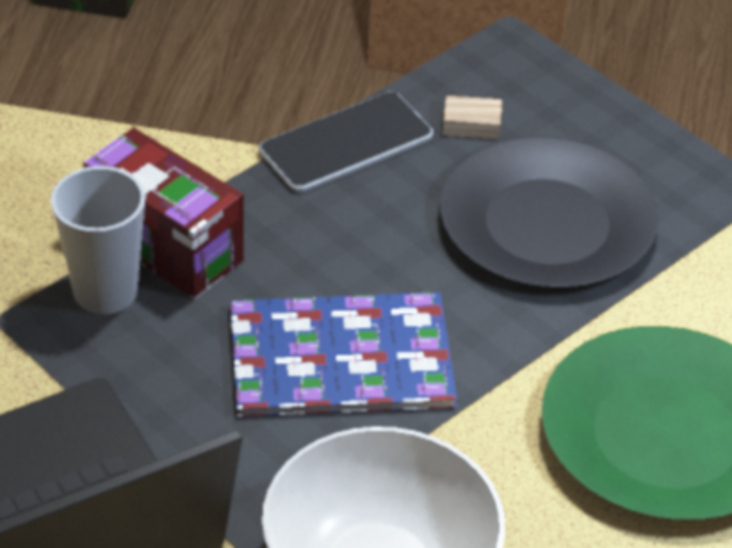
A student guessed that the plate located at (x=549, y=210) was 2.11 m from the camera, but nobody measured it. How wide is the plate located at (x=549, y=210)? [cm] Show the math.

Depth ≈ 182.0 cm
Edges: (442, 211), (658, 211)
Apparent size = 658 − 442 = 216 px
Focal length ≈ 2080 px
Actual size = depth × apparent size ÷ focal length = 182.0 × 216 ÷ 2080 = 18.9 cm
